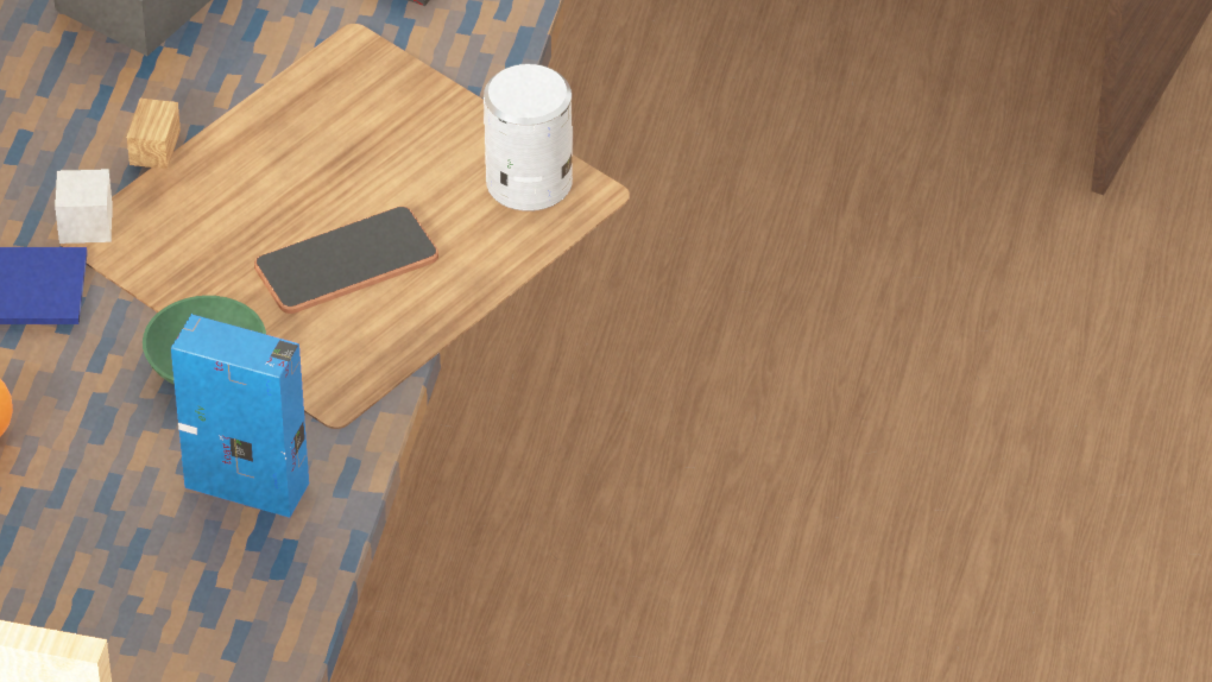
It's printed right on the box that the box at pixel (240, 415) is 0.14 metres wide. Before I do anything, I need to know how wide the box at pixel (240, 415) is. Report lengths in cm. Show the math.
True size = 14.0 cm (from the question)
No estimate is needed, so the answer is 14.0 cm.
